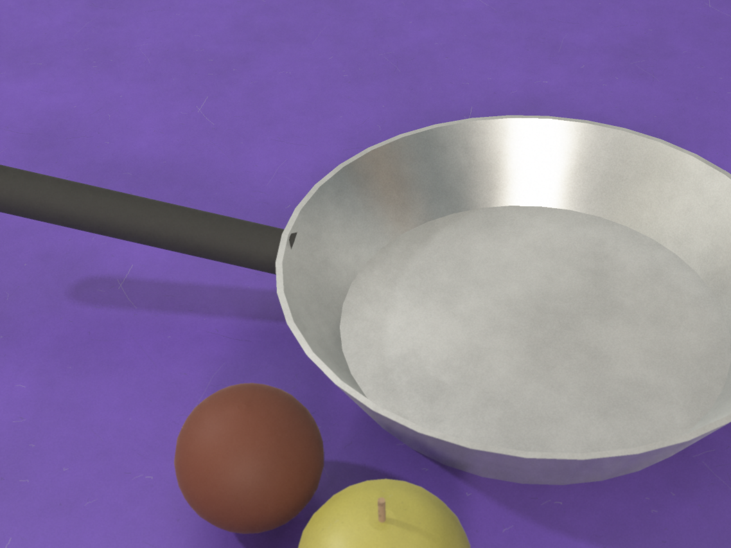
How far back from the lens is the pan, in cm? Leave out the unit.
52.2
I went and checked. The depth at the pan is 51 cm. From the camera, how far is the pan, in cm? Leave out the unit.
51
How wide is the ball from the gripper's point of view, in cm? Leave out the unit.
5.4
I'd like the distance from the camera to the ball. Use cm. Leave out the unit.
37.2
